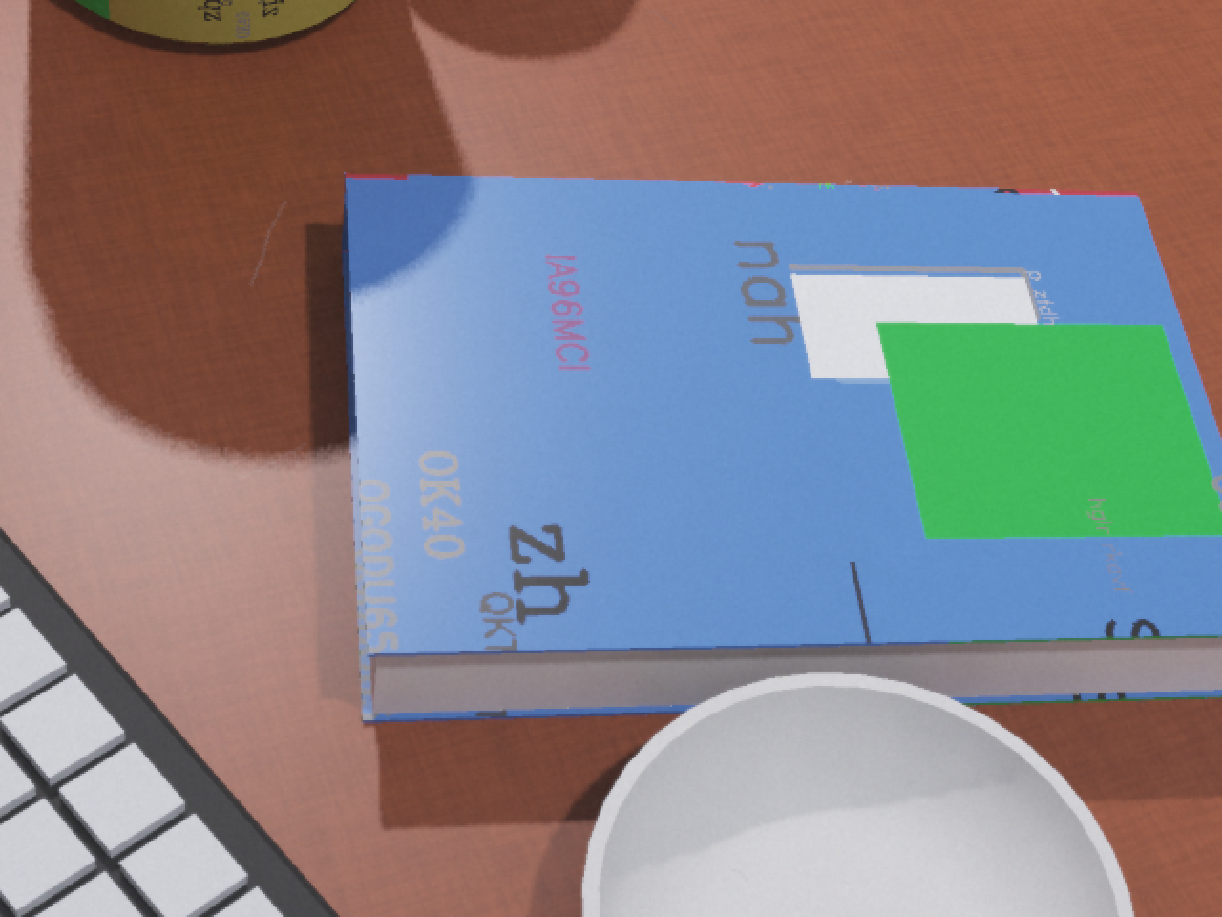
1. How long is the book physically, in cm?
19.1
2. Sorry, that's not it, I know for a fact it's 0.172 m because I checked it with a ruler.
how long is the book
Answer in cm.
17.2
